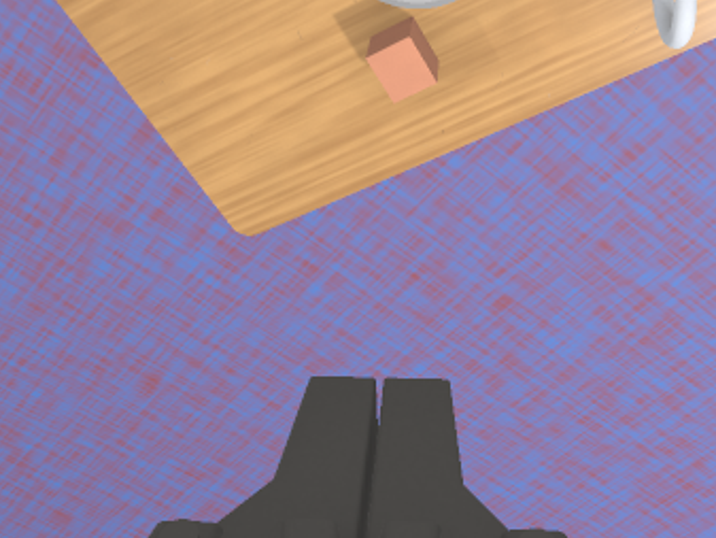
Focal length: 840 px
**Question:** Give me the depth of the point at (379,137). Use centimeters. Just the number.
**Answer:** 48.6

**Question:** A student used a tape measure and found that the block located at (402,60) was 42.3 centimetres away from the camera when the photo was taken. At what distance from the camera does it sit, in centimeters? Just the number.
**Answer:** 42.3

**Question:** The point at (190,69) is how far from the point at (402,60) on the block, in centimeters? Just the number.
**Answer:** 12.6

